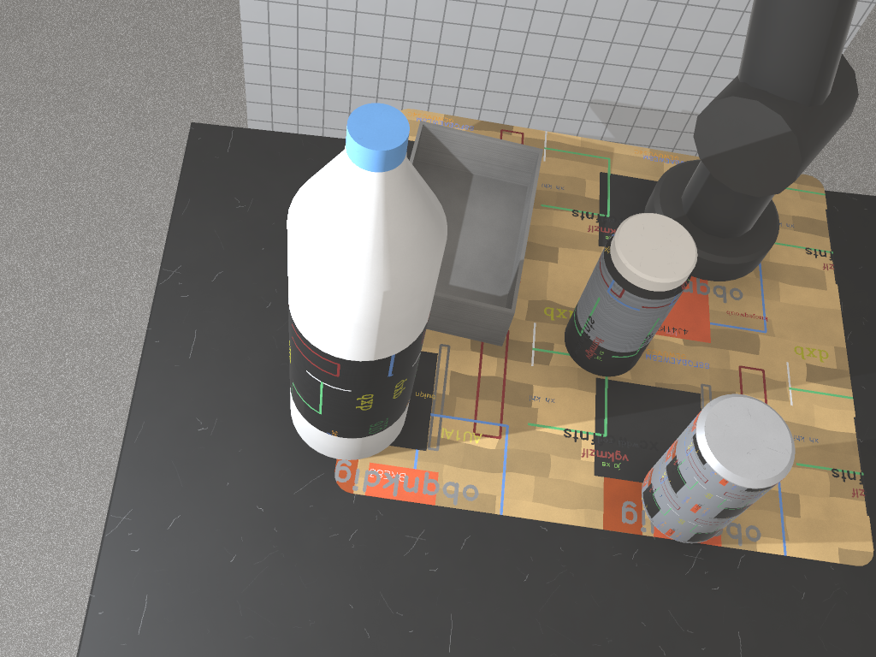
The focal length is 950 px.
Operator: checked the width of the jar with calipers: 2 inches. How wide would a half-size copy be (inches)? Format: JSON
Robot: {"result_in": 1}
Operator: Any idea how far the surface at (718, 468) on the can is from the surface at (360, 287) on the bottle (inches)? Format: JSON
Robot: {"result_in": 8.7}
